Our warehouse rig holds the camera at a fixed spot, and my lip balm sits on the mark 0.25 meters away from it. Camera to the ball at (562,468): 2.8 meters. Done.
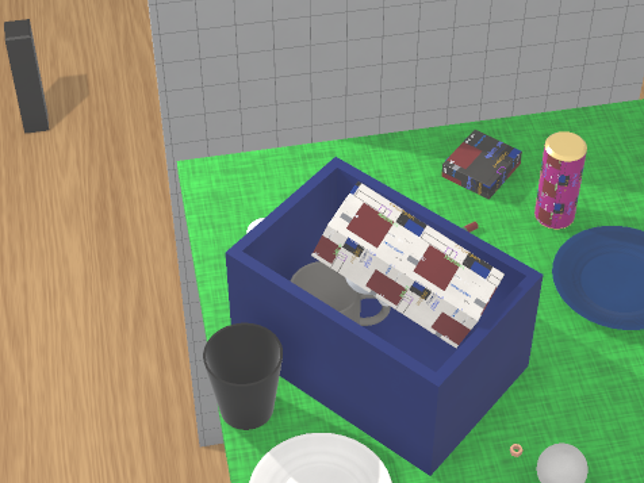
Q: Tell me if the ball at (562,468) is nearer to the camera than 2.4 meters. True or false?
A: false
